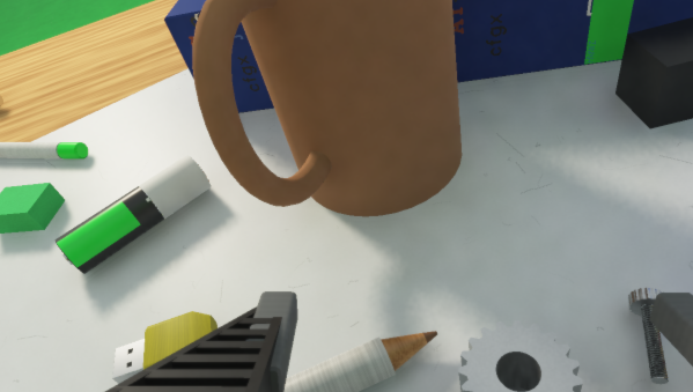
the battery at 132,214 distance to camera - 20.8 centimetres
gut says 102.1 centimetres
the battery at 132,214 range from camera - 20.8 centimetres
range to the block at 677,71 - 18 centimetres
